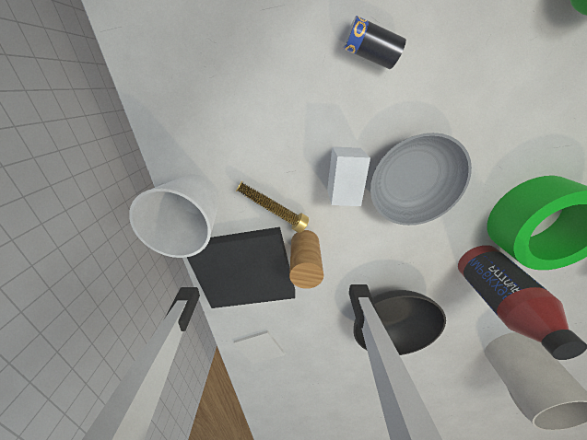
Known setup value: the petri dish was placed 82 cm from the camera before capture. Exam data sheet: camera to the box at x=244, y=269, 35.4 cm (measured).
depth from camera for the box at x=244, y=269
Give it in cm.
35.4 cm
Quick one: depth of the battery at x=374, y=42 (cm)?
~22 cm
